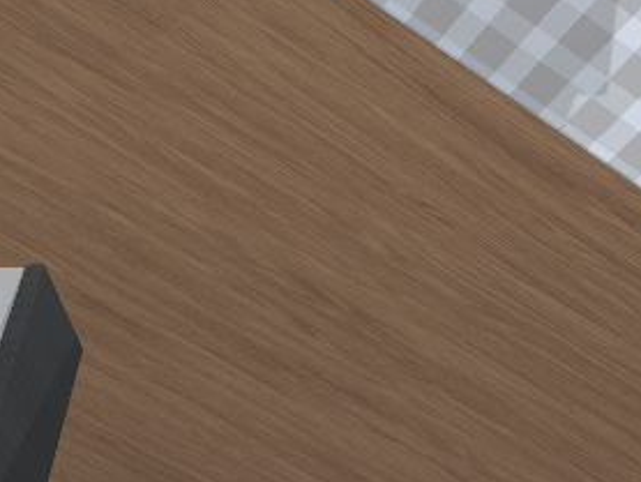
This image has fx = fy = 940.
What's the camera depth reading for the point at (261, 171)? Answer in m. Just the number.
1.42

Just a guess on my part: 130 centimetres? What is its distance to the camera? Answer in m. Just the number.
1.42

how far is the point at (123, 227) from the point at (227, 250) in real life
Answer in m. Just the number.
0.17

